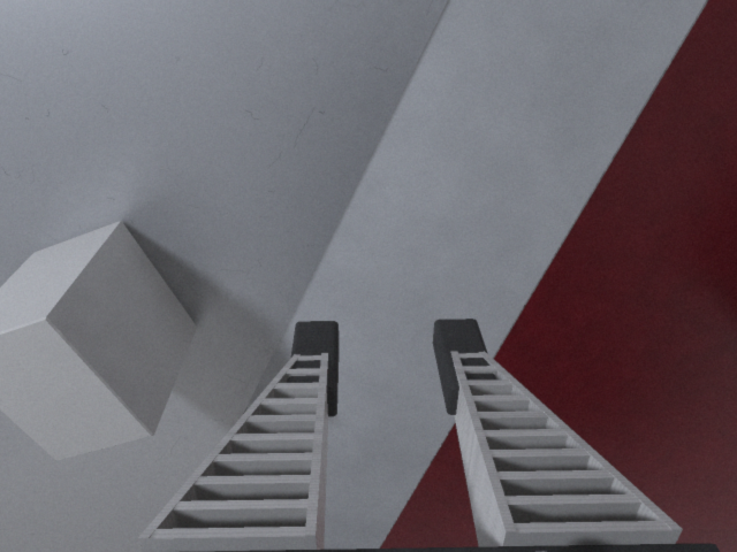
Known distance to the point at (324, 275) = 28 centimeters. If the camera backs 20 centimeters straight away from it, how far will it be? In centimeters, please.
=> 48
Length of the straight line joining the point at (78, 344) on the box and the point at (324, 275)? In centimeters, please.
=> 11.9
